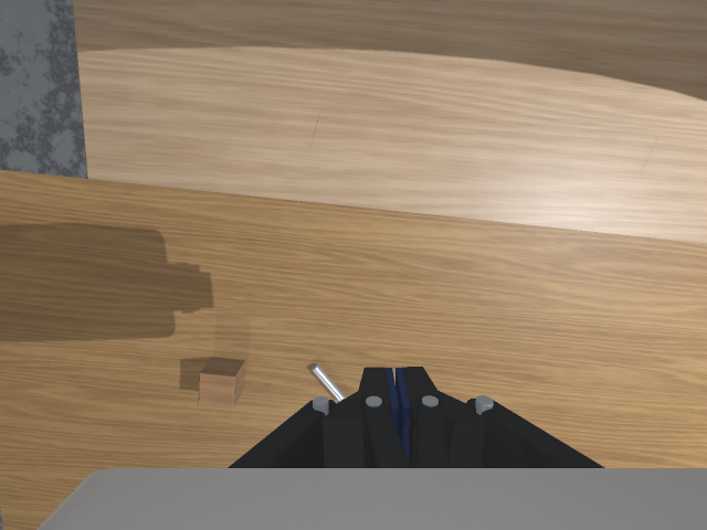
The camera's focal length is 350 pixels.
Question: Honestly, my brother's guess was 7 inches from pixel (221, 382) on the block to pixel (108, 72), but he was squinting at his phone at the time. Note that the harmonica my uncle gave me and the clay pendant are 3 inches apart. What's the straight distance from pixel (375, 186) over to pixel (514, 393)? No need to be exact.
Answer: 7 inches

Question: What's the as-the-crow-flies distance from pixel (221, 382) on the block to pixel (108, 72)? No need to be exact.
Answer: 8 inches

